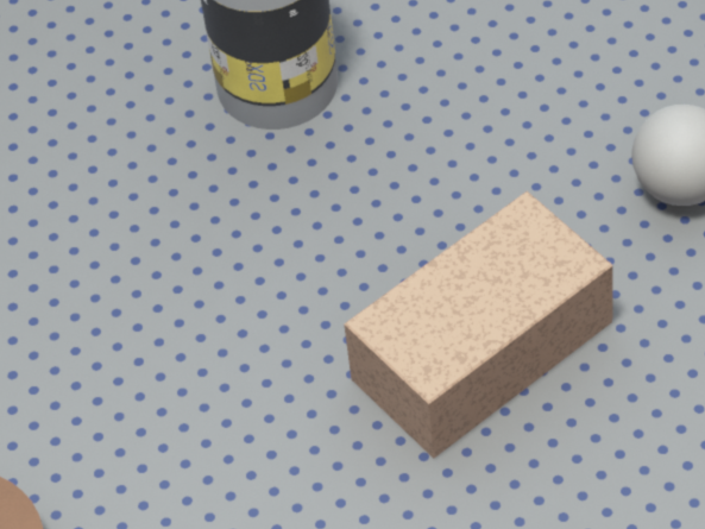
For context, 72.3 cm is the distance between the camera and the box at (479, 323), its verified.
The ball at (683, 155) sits 75.5 cm from the camera.
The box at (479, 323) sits 72.3 cm from the camera.
